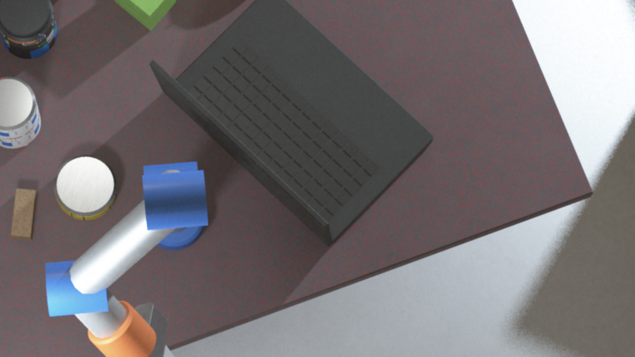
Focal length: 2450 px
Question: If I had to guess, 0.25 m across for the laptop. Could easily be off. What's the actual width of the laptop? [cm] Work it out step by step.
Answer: Distance from the camera ≈ 335.7 cm
Opposite edges: (217, 37), (382, 192)
Size in pixels = √((382 − 217)² + (192 − 37)²) = 226 px
Actual size = distance from the camera × size in pixels / focal length = 335.7 × 226 / 2450 = 31.0 cm
